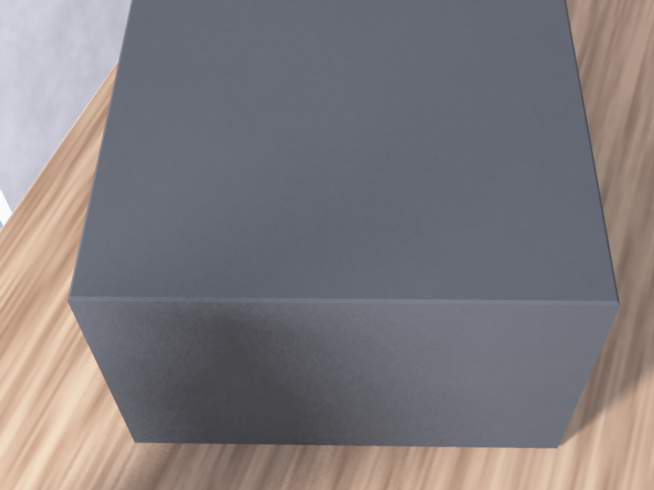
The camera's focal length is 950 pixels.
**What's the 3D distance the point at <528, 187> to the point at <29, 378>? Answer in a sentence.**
The distance from the point at <528, 187> to the point at <29, 378> is 18 cm.

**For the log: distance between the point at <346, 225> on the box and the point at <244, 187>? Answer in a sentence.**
Between the point at <346, 225> on the box and the point at <244, 187>, the distance is 3 cm.

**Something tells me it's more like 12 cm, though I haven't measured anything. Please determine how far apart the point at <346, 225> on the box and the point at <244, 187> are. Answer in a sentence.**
Taking depth into account, the point at <346, 225> on the box and the point at <244, 187> are 3 cm apart.

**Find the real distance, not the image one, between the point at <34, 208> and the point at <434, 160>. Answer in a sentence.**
Taking depth into account, the point at <34, 208> and the point at <434, 160> are 18 cm apart.

